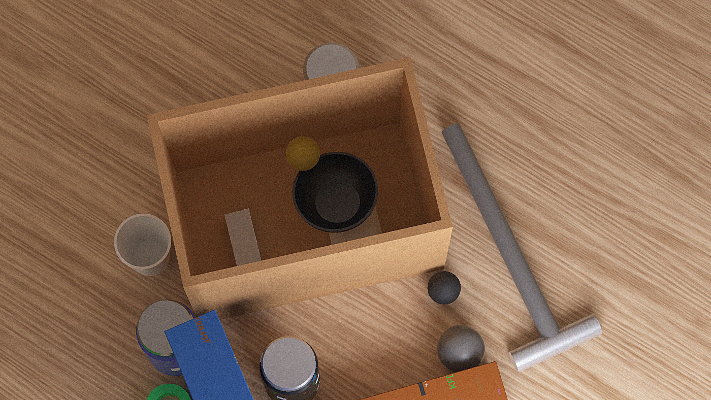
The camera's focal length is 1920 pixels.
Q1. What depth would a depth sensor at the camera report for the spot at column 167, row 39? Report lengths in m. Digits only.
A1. 2.38

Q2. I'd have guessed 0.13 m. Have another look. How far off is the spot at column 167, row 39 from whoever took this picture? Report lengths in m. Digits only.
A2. 2.38

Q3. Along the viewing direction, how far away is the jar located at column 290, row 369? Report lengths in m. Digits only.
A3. 2.15

